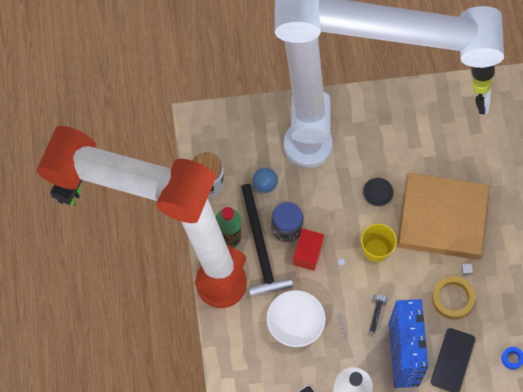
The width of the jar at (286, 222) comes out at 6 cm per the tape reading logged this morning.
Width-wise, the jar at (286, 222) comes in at 6 cm.
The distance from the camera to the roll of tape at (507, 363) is 259 cm.
